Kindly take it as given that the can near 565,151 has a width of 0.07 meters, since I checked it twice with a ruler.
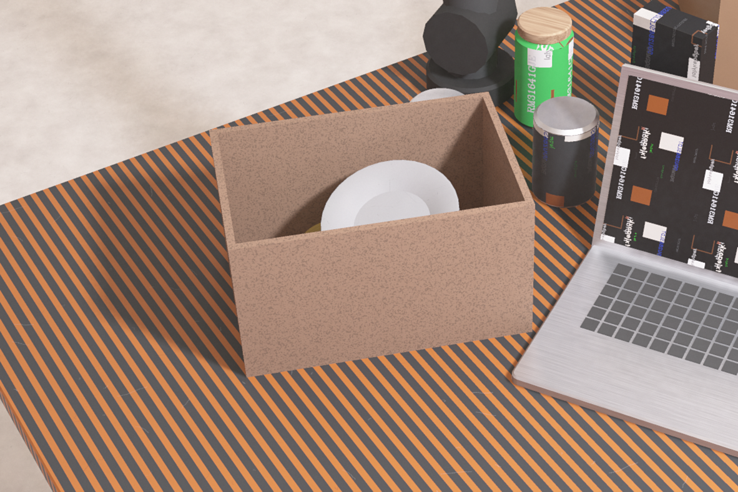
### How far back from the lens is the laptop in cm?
Approx. 158 cm

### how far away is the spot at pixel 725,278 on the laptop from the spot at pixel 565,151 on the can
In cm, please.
Approx. 22 cm

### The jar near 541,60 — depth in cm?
Approx. 175 cm

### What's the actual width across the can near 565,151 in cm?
7 cm

